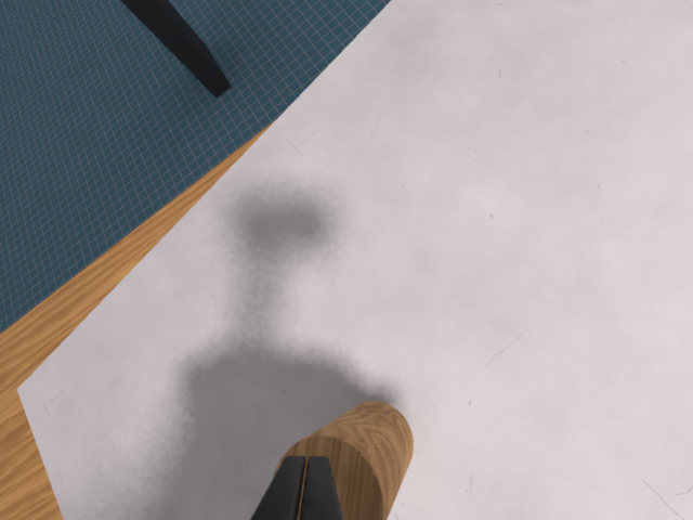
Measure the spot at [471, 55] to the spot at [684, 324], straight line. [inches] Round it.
7
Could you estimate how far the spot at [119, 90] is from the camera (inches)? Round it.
71
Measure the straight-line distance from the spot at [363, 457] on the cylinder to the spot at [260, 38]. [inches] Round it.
73
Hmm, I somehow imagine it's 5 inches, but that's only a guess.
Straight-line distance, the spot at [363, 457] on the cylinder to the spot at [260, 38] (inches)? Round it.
73
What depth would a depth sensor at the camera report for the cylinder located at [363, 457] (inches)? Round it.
4
